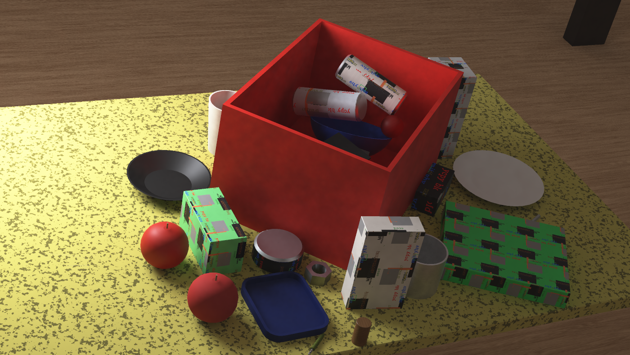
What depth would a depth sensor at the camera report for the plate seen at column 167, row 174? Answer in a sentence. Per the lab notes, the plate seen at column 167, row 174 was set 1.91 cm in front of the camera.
1.91 cm can't be right. It looks like about 1.91 m.
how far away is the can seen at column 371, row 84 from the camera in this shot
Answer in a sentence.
It's roughly 1.96 m from the lens.
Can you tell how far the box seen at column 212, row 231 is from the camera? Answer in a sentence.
The box seen at column 212, row 231 sits about 1.69 m away.
